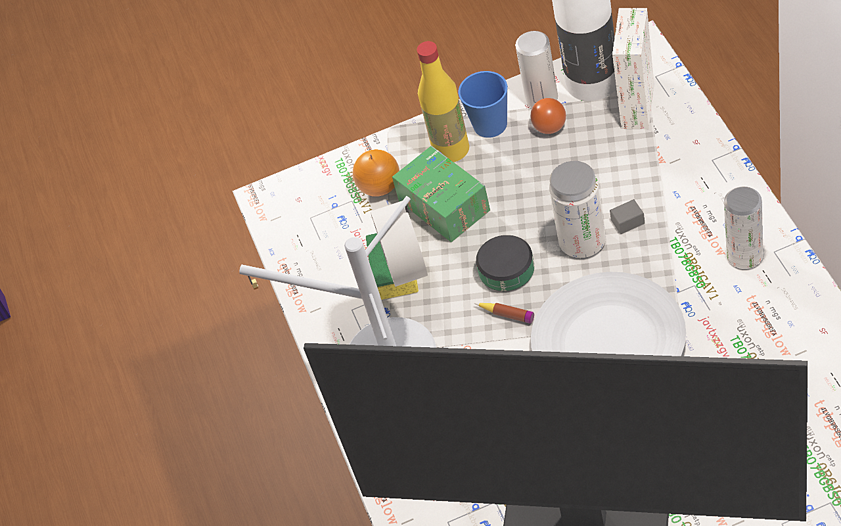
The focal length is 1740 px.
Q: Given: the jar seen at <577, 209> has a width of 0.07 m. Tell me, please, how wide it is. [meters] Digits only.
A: 0.07
